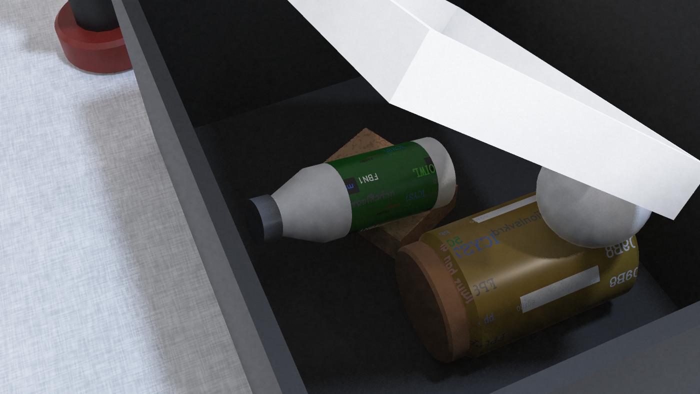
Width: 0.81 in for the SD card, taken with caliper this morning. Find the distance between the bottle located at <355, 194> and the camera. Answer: 19 in
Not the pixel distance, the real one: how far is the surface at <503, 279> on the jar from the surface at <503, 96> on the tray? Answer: 7 in
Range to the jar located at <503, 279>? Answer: 18 in
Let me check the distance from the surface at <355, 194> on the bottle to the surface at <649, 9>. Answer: 8 in
